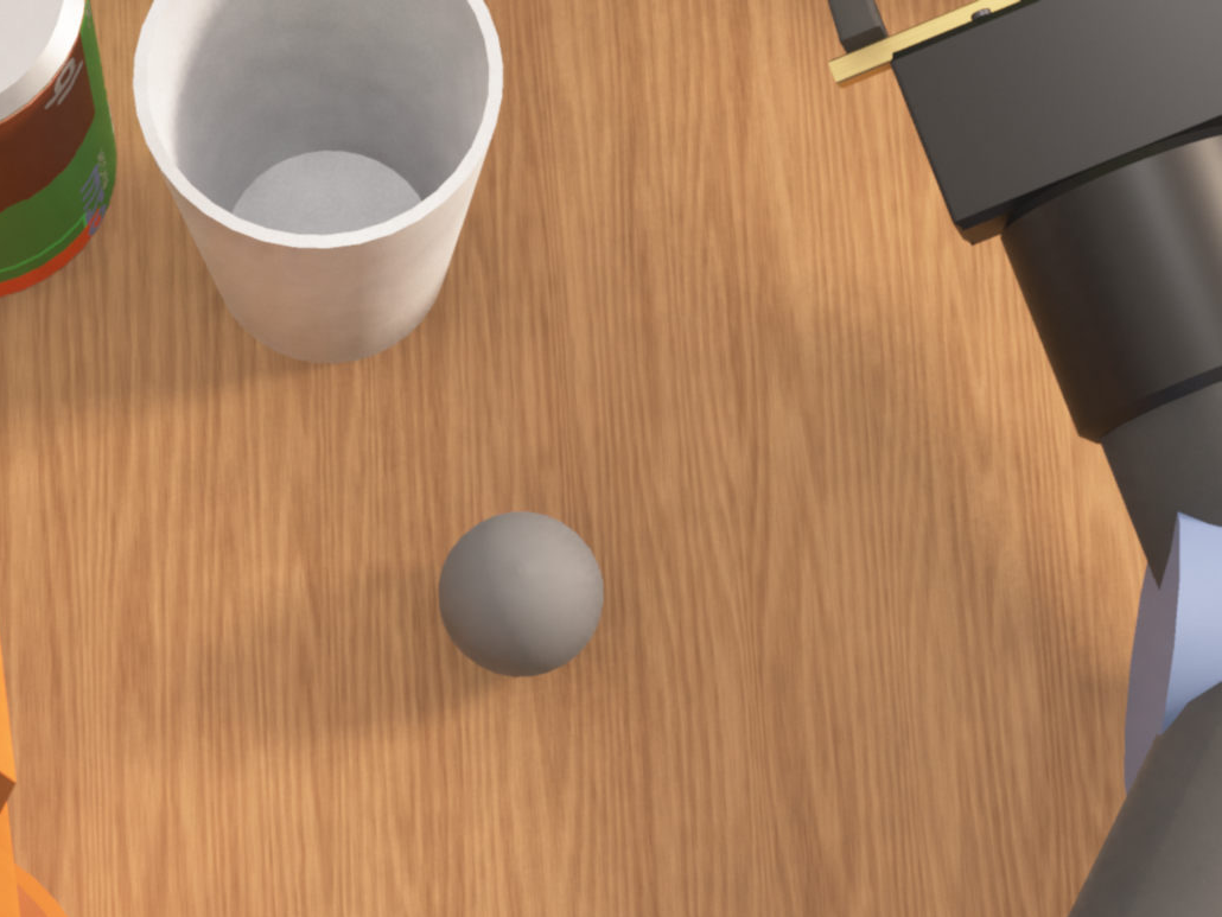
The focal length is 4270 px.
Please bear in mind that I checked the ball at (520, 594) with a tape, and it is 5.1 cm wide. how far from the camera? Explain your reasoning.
True size ~ 5.1 cm (your figure)
Opposite edges: (439, 594), (602, 594)
Size in pixels = 602 - 439 = 163 px
Distance from the camera = focal length * true size / size in pixels = 4270 * 5.1 / 163 = 133.6 cm
